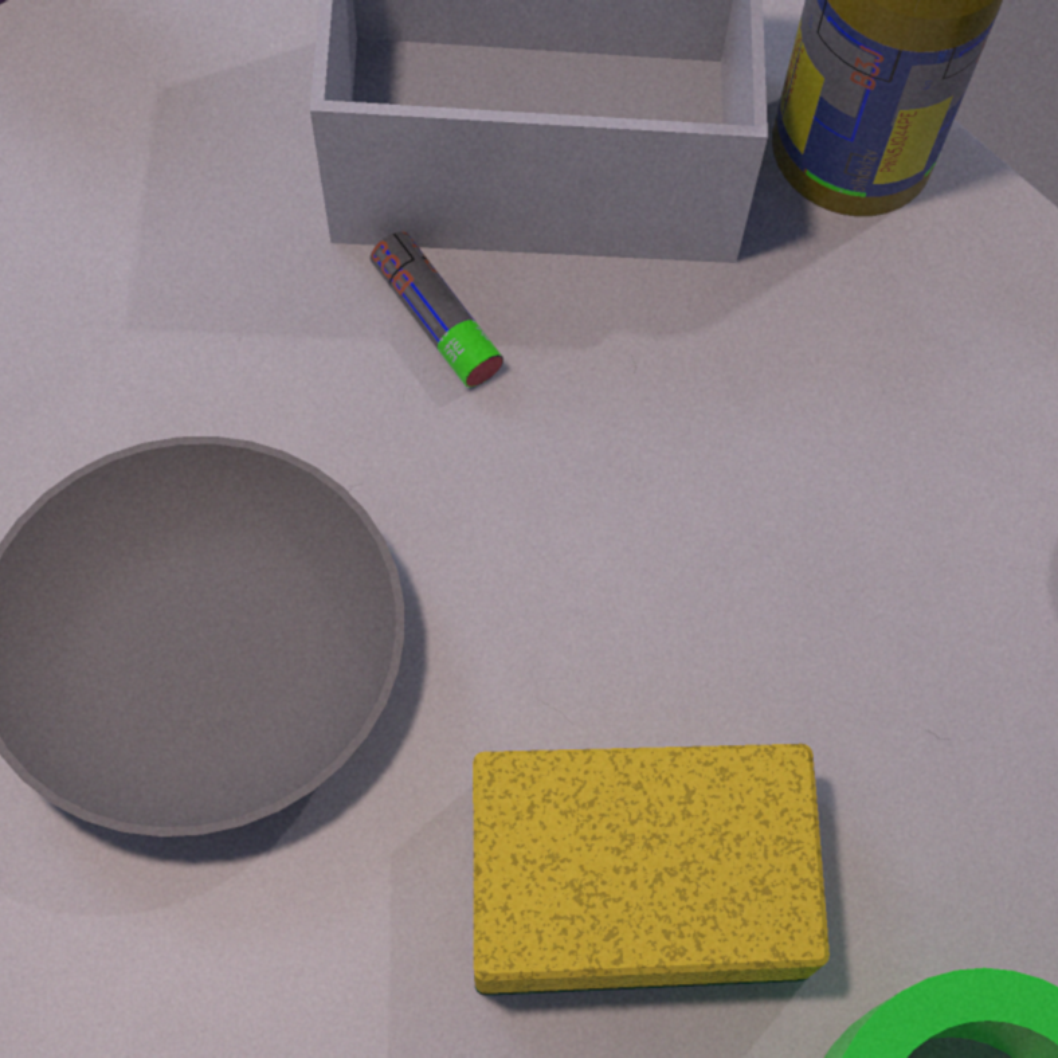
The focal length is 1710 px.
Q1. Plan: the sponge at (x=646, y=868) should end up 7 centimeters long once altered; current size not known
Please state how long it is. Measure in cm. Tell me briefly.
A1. Roughly 11.3 centimeters.

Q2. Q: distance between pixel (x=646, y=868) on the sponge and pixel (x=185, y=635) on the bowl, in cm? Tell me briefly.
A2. Looks like 18.5 centimeters.

